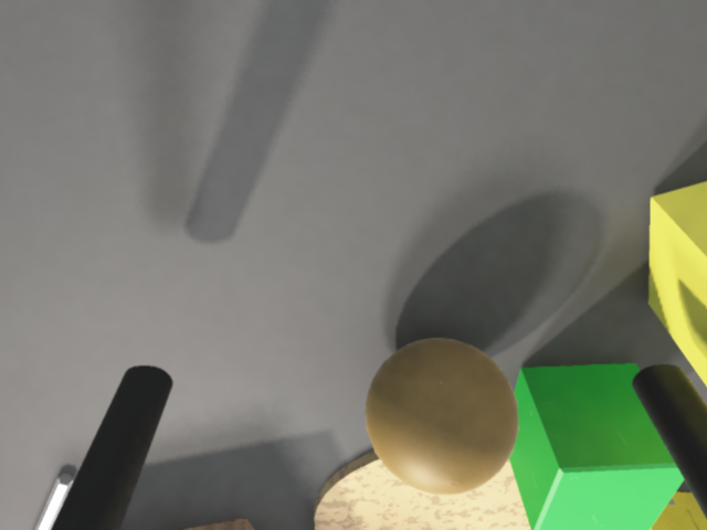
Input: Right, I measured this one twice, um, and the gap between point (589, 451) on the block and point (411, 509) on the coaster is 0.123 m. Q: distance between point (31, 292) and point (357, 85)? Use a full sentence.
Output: From point (31, 292) to point (357, 85) it is 0.136 m.
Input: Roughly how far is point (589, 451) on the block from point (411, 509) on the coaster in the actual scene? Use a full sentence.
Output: The vector from point (589, 451) on the block to point (411, 509) on the coaster has a length of 0.123 m.
